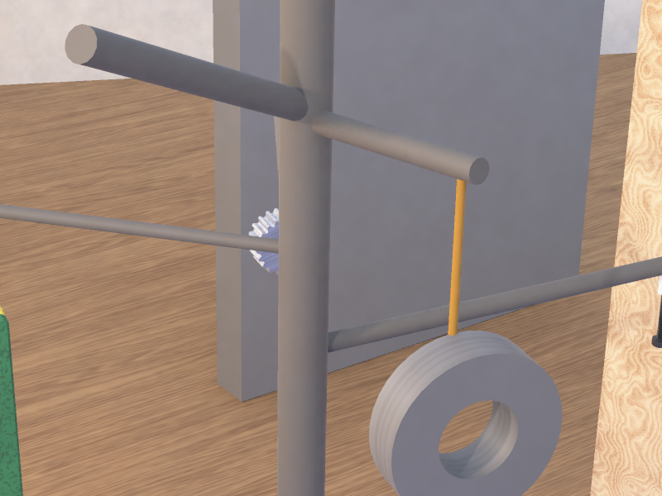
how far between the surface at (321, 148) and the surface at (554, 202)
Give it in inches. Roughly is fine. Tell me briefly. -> Close to 83 inches.
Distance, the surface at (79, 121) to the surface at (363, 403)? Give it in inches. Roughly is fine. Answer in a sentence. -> The distance is about 56 inches.
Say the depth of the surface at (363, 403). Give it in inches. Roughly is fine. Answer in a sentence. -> Its depth is about 94 inches.
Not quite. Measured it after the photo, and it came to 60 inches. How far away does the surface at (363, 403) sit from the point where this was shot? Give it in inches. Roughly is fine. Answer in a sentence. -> The depth is 60 inches.
